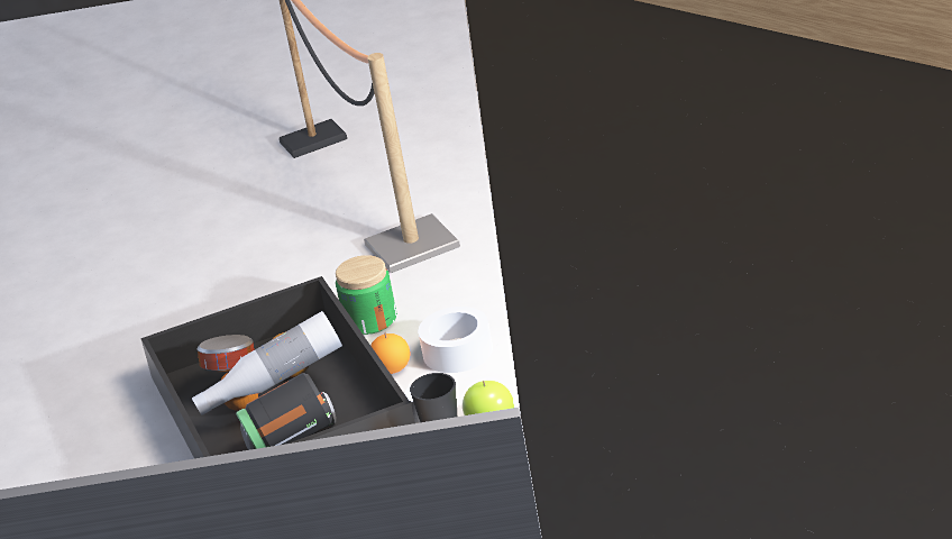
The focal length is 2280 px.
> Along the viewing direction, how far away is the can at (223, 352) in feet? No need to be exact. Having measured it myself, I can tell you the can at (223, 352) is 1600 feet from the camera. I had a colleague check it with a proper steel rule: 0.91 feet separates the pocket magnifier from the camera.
Roughly 11 feet. The 1600 feet figure must have the wrong number or unit.
